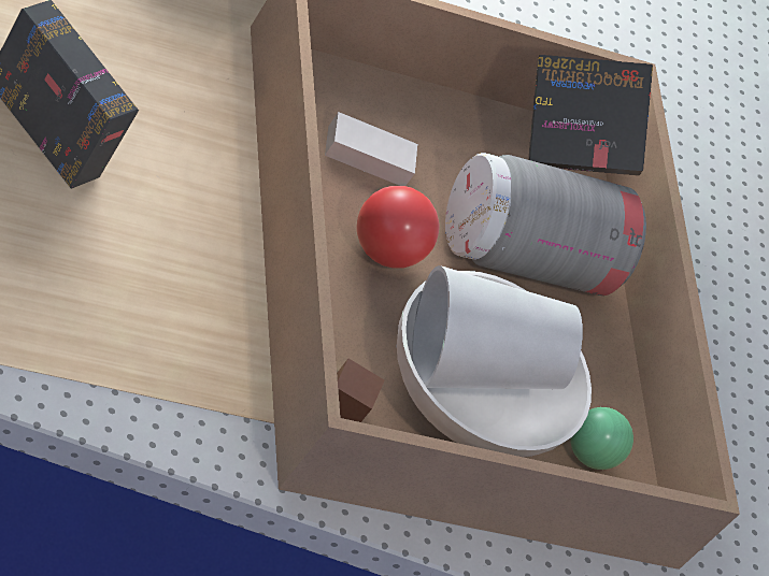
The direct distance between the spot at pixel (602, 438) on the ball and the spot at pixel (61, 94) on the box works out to 1.4 ft.
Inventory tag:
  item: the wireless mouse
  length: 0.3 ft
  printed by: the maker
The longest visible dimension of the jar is 0.5 ft.
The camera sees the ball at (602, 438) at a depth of 5.3 ft.
